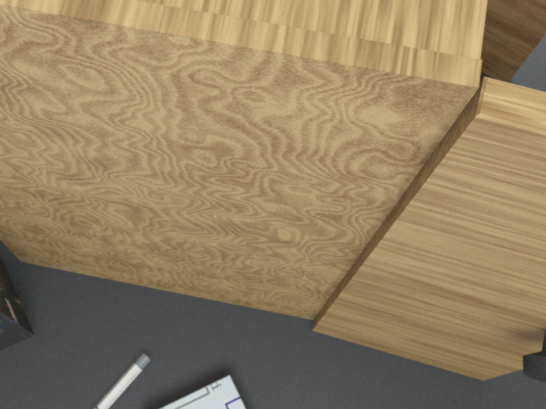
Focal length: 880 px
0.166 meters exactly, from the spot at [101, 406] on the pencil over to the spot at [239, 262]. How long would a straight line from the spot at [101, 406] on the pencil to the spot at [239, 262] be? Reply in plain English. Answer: According to the information above, 0.166 meters.
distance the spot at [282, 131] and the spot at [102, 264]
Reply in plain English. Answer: I get 0.299 meters.
